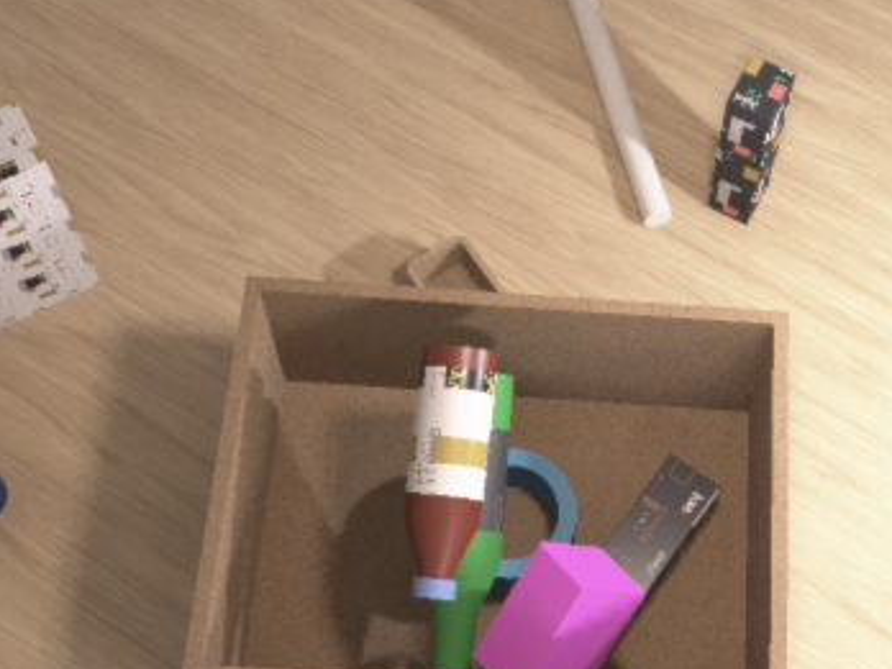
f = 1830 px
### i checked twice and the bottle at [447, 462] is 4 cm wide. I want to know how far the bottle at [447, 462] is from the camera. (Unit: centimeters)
The camera is 98 cm from the bottle at [447, 462].

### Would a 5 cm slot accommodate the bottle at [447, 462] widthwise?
Yes

